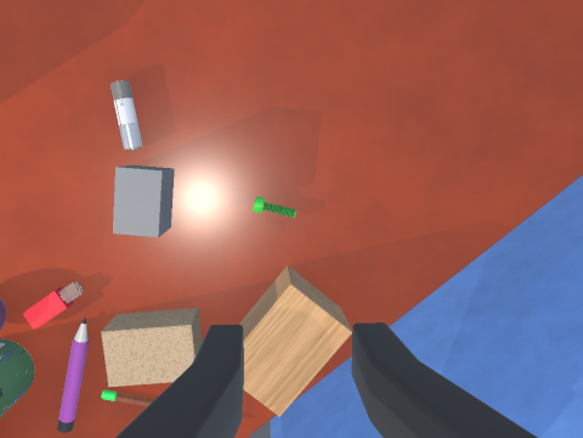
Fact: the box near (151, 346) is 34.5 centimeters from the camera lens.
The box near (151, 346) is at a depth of 34.5 centimeters.
